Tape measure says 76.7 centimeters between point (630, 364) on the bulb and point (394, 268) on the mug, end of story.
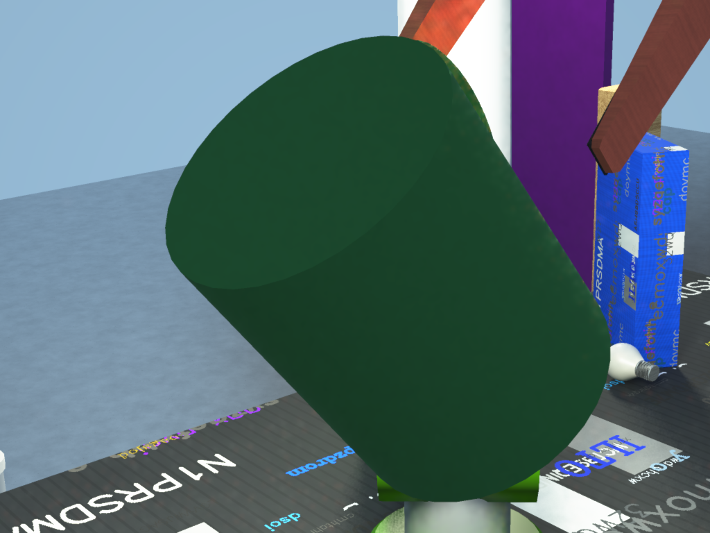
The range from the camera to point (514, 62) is 330.6 centimeters.
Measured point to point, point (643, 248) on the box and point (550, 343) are 73 centimeters apart.
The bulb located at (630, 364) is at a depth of 97.2 centimeters.
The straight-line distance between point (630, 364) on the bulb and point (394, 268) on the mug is 76.7 centimeters.
